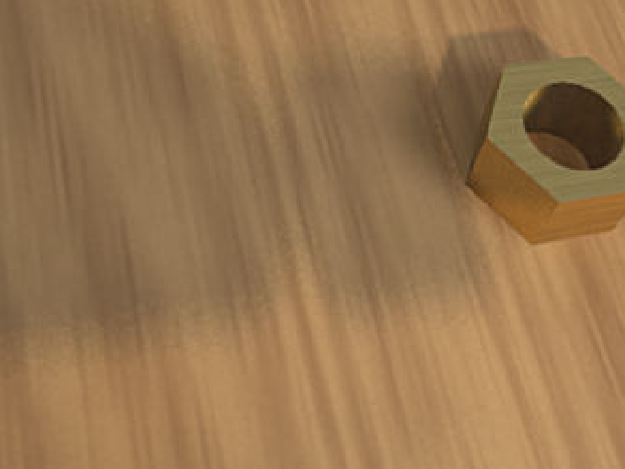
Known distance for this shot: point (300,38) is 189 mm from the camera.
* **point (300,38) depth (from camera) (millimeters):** 189
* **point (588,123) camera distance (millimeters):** 175
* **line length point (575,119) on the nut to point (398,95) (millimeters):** 38
